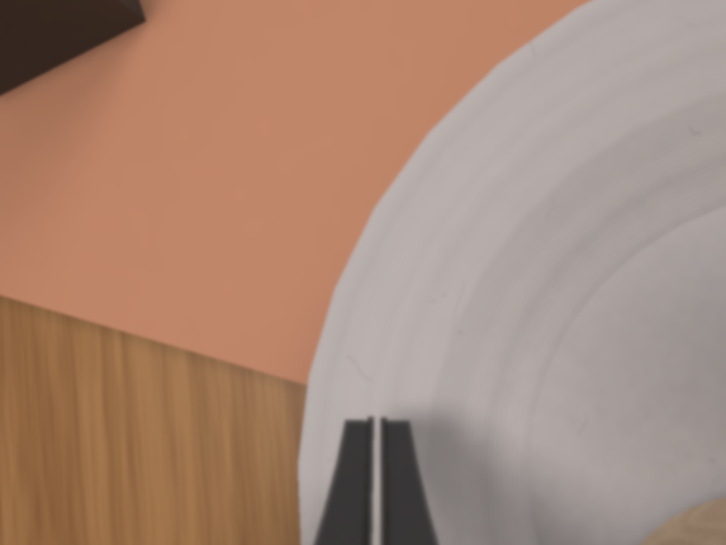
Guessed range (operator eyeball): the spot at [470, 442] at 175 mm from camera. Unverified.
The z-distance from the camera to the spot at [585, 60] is 128 mm.
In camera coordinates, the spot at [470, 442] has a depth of 140 mm.
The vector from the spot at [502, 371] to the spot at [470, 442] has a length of 16 mm.
